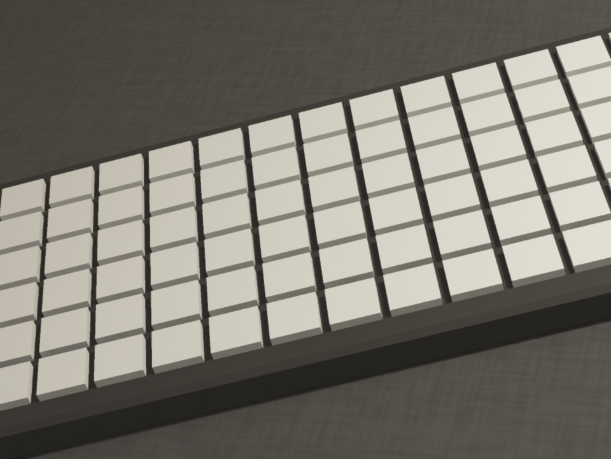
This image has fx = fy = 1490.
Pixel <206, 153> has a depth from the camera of 53.7 centimetres.
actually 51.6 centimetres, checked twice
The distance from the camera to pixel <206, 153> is 51.6 centimetres.
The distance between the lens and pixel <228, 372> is 43.9 centimetres.
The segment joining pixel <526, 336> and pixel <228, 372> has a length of 8.8 centimetres.
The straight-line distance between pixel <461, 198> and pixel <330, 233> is 4.3 centimetres.
